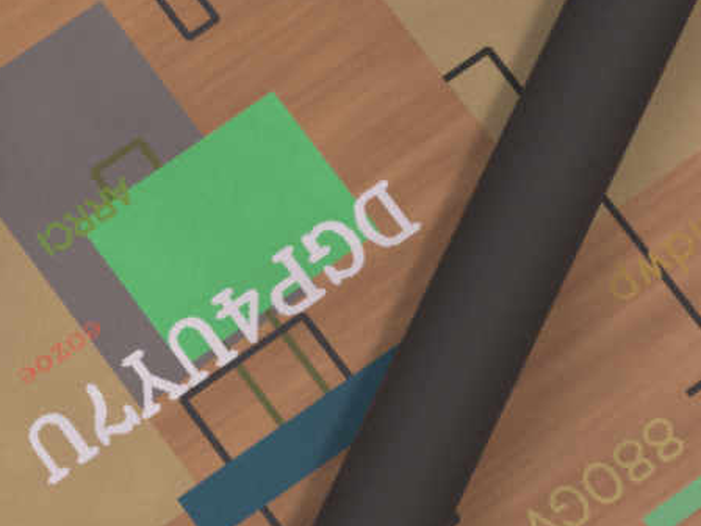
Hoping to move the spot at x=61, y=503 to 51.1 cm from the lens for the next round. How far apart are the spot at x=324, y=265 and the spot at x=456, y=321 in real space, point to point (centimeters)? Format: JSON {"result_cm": 4.1}
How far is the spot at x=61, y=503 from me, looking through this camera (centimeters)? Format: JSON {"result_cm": 85.2}
